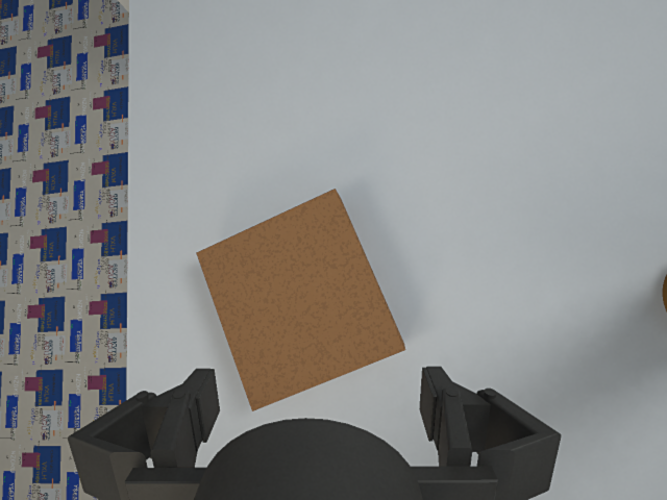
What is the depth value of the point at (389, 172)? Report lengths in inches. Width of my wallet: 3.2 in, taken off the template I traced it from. 15
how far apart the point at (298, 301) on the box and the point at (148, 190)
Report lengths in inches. 9.3
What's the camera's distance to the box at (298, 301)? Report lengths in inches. 13.4
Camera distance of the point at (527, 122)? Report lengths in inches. 14.3
